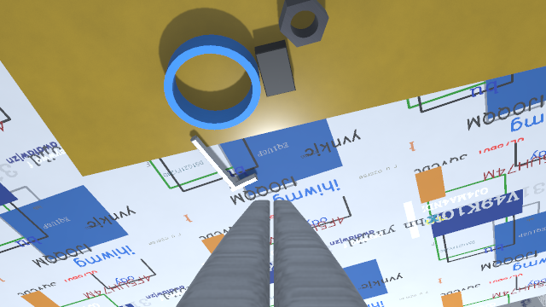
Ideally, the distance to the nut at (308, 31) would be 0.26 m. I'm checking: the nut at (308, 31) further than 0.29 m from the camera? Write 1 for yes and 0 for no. 1
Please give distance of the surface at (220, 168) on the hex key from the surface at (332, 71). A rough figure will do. Roughly 0.17 m.
